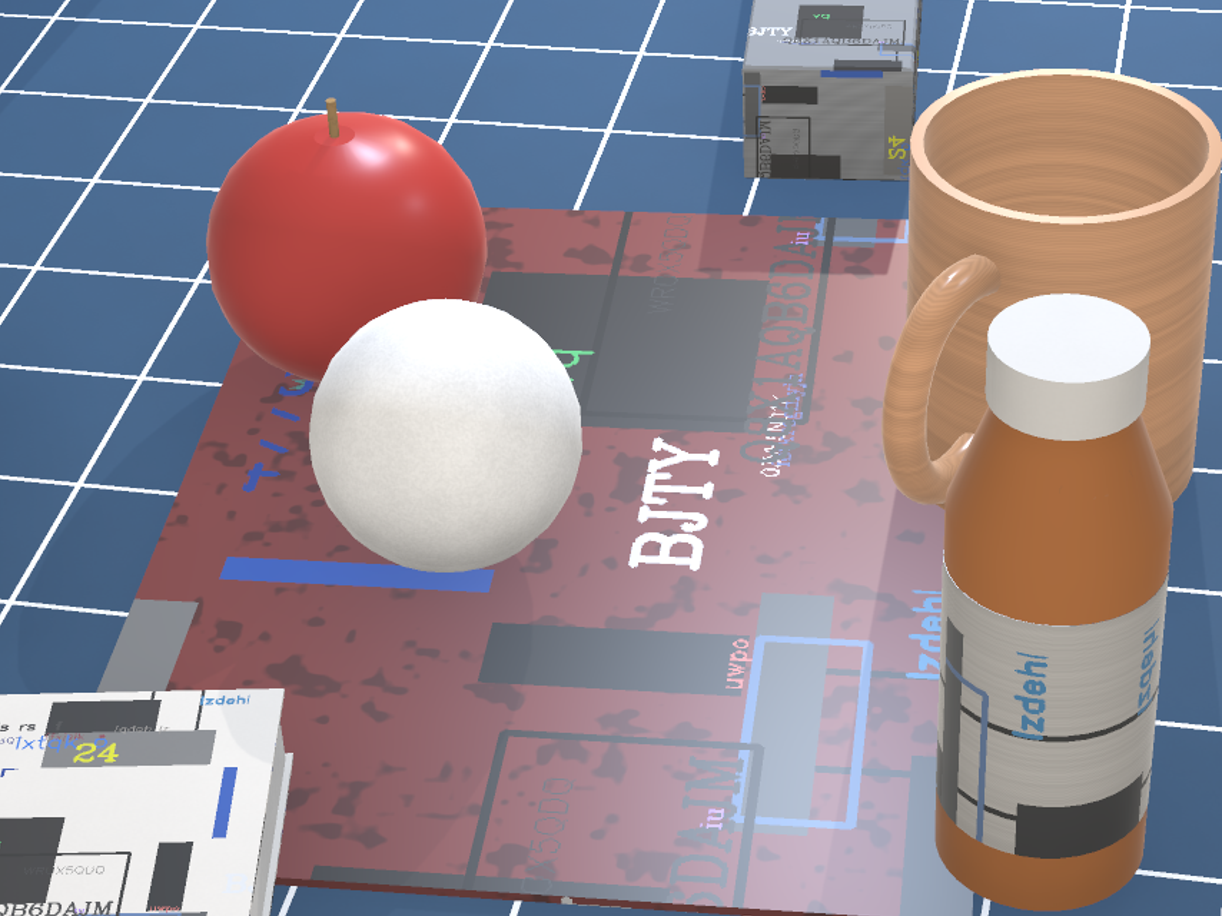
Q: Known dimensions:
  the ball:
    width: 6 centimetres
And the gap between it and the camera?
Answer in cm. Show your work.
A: Physical size = 6.0 cm (your figure)
Endpoints: (309, 435), (581, 435)
Apparent size = 581 - 309 = 272 px
Focal length: about 3000 px
Depth = focal length * physical size / apparent size = 3000 * 6.0 / 272 = 66.2 cm
